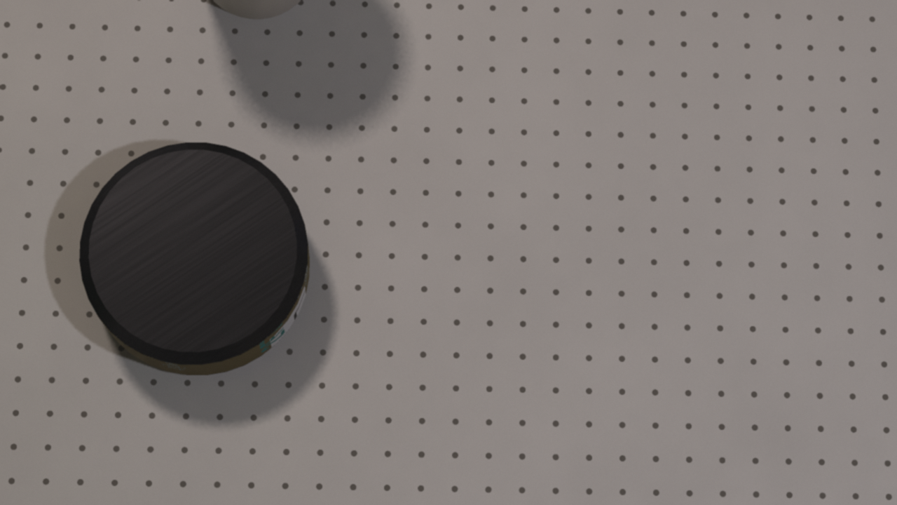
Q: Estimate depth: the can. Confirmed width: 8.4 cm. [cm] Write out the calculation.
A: Real size ~ 8.4 cm (your figure)
Opposite edges: (79, 258), (309, 258)
Apparent size = 309 - 79 = 230 px
Focal length ~ 1920 px
Distance from the camera = focal length * real size / apparent size = 1920 * 8.4 / 230 = 70.1 cm
